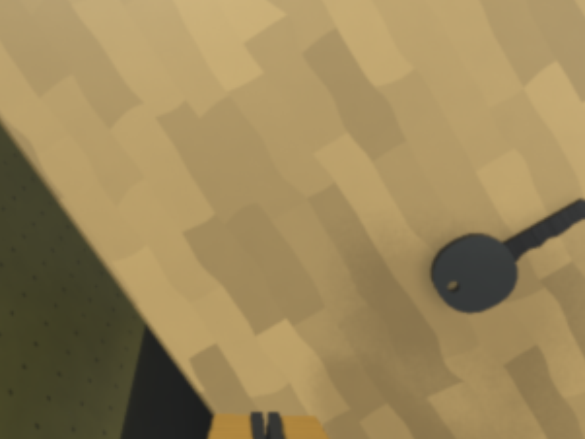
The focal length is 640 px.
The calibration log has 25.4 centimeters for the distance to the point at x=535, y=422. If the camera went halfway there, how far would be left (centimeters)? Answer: 12.7 centimeters
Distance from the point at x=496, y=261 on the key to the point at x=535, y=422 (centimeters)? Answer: approx. 6.6 centimeters
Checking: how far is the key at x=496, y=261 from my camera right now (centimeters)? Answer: approx. 22.7 centimeters
